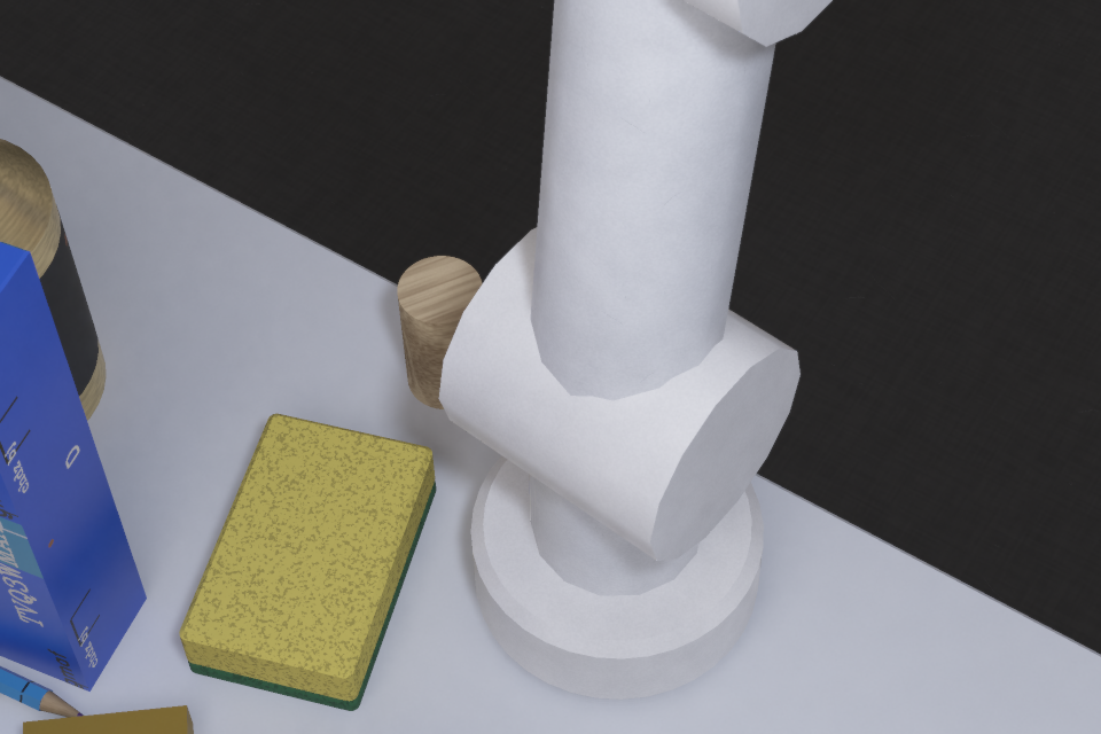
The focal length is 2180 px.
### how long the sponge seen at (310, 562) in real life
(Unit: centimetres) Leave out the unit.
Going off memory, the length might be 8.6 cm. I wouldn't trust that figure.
8.9

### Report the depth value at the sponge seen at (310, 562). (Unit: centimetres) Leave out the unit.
68.8

